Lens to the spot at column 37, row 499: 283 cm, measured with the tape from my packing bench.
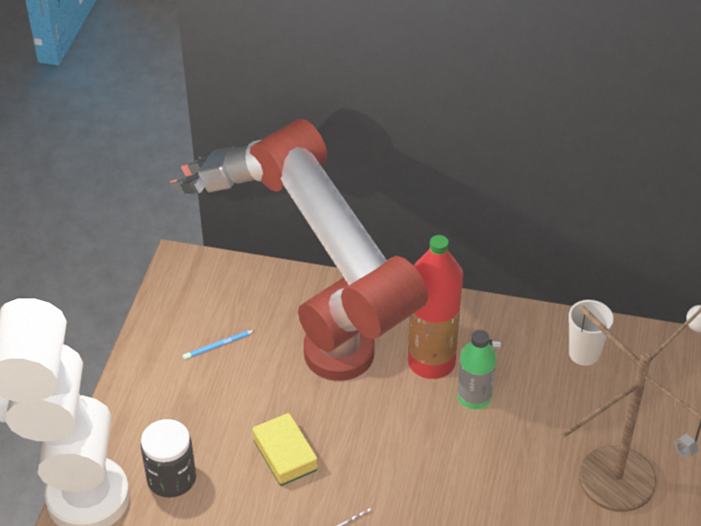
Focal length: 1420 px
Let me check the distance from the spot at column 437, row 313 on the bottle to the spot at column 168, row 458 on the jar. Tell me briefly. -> Straight line: 47 cm.
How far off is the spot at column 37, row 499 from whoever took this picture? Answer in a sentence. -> That's 283 cm.
